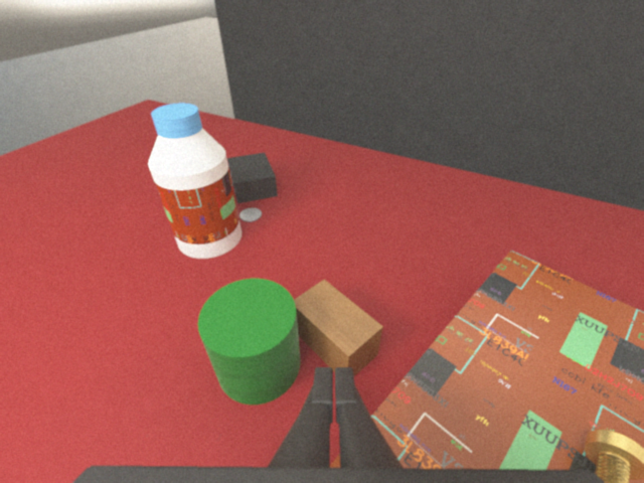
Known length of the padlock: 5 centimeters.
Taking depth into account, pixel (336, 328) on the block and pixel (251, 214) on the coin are 17 centimeters apart.
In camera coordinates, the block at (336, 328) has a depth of 20 centimeters.
